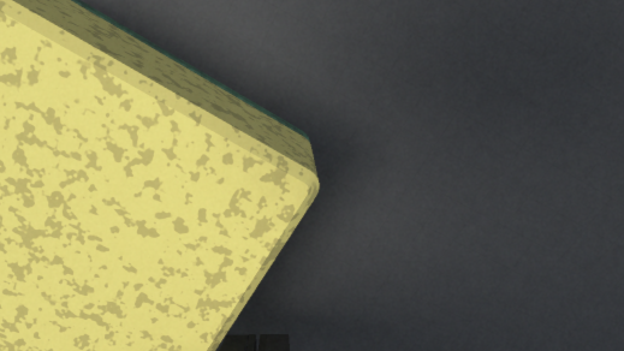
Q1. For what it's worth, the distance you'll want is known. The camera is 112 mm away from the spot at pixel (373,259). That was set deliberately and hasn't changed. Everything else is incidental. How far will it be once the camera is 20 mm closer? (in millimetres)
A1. 92 mm

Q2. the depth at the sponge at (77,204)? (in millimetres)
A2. Approx. 66 mm

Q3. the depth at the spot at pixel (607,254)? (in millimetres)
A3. Approx. 115 mm

